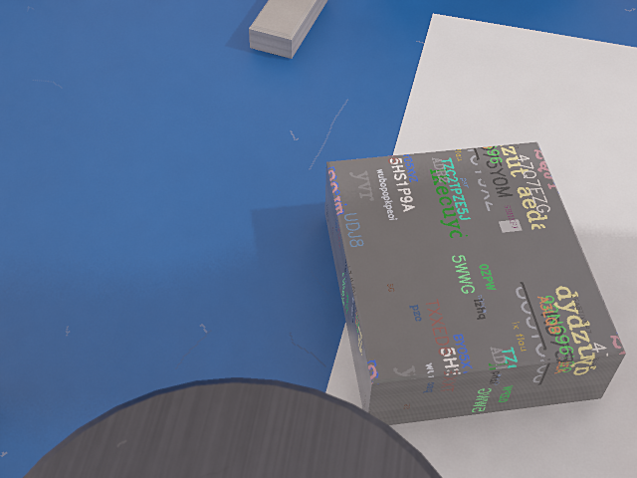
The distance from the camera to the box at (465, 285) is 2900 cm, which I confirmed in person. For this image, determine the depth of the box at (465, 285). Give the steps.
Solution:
2900 cm can't be right, so I'll go by the picture.
Actual size ≈ 7.5 cm
Opposite edges: (341, 295), (588, 264)
Size in the image = √((588 - 341)² + (295 - 264)²) = 249 px
Focal length ≈ 880 px
Depth = focal length × actual size / size in the image = 880 × 7.5 / 249 = 26.5 cm
